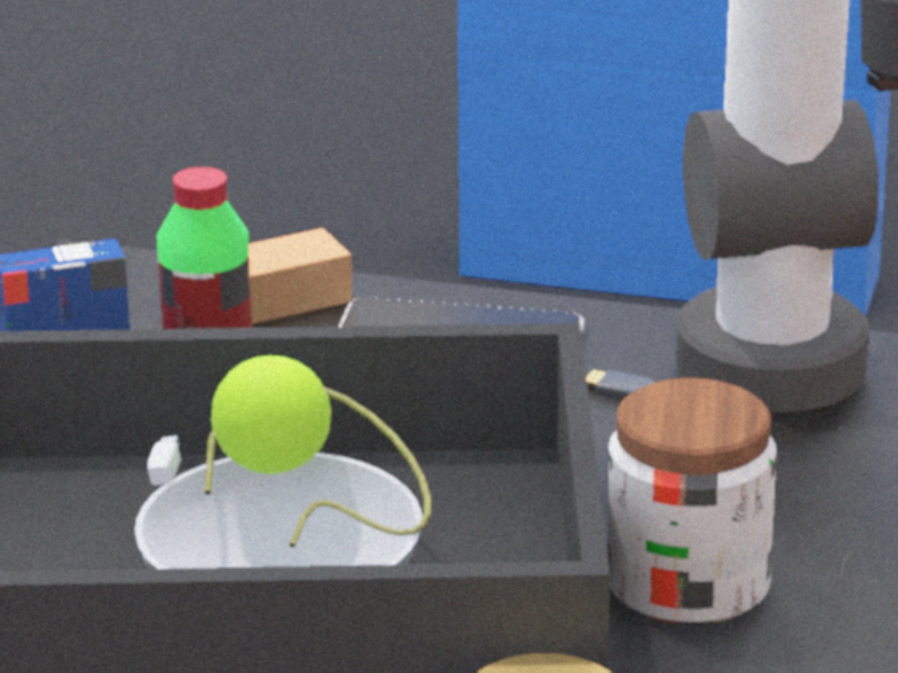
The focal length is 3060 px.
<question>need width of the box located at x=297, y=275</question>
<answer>0.2 ft</answer>
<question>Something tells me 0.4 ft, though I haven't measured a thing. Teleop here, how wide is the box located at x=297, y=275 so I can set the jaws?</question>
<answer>0.2 ft</answer>
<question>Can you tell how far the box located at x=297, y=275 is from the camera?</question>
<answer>6 ft</answer>
